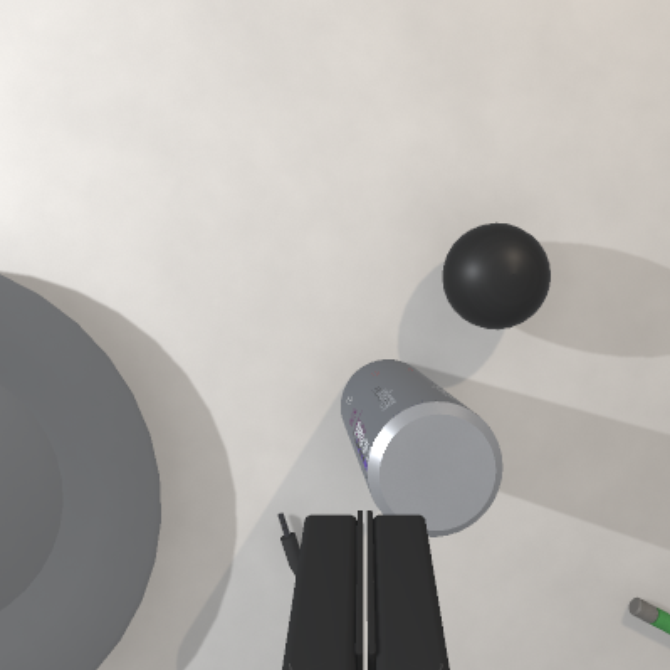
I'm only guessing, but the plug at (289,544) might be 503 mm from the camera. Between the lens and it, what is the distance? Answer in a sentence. I'd say 381 mm.
